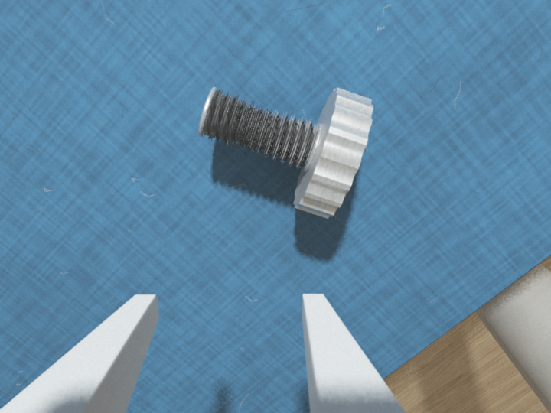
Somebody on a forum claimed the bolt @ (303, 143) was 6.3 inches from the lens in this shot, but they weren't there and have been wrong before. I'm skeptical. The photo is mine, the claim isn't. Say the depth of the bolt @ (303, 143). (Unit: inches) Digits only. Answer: 6.5
